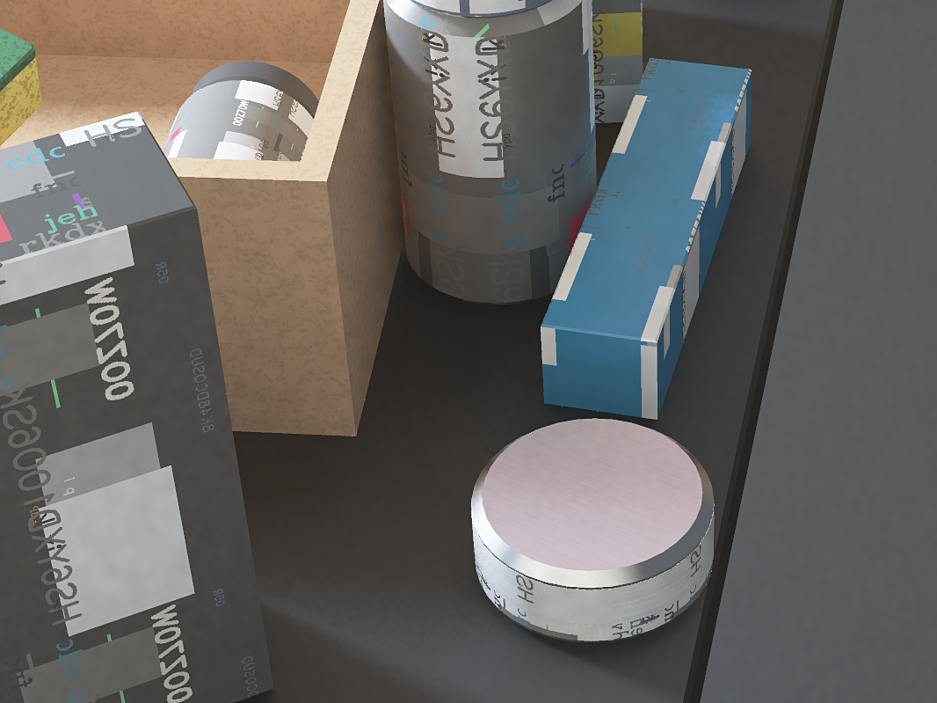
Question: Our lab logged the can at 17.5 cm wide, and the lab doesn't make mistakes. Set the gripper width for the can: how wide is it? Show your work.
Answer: Physical size = 17.5 cm (from the question)
There's nothing to calculate: the width is 17.5 cm.
